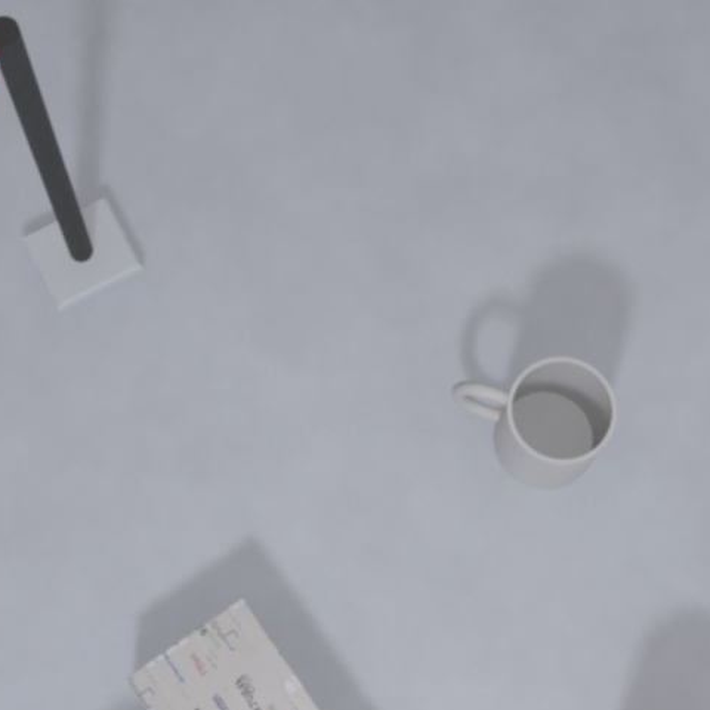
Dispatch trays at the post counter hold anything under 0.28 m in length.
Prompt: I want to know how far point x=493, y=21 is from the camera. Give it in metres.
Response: About 1.53 m

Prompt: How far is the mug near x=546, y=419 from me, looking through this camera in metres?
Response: About 1.45 m

